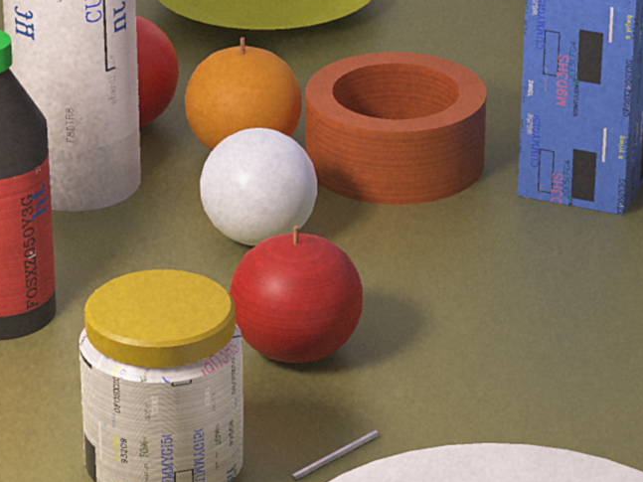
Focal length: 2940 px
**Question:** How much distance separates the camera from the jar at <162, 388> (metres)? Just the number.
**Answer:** 1.41

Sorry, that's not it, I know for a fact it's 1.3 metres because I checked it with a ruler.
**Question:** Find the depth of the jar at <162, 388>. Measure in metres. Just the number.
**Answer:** 1.3

